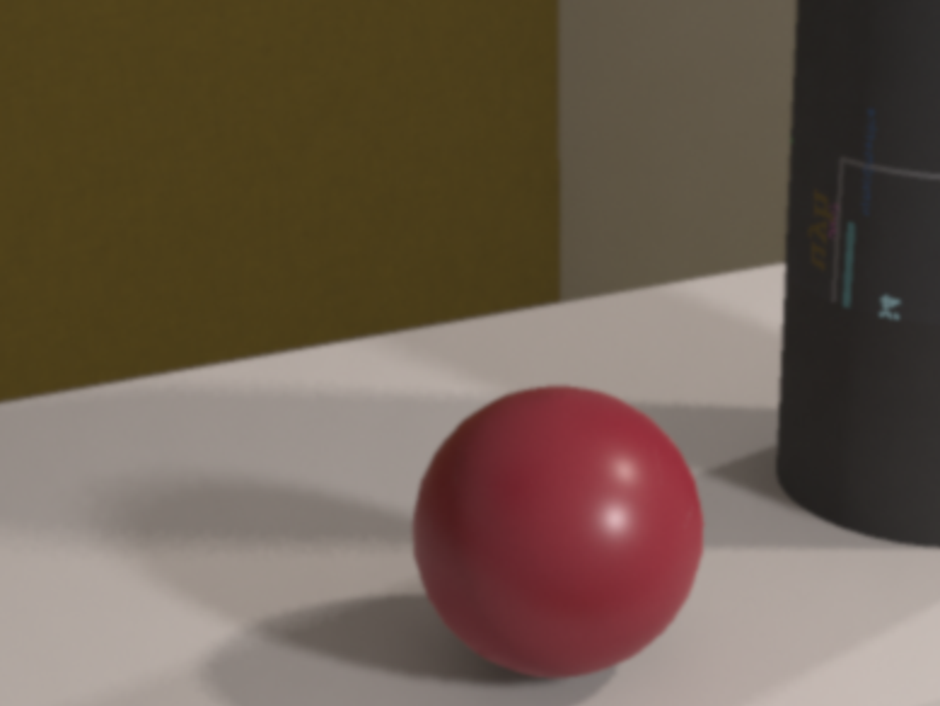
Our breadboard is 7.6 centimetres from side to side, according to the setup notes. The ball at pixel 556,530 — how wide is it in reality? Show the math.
Depth ≈ 28.2 cm
Endpoints: (414, 530), (701, 530)
Size in pixels = 701 - 414 = 287 px
Focal length ≈ 1980 px
Actual size = depth × size in pixels / focal length = 28.2 × 287 / 1980 = 4.1 cm
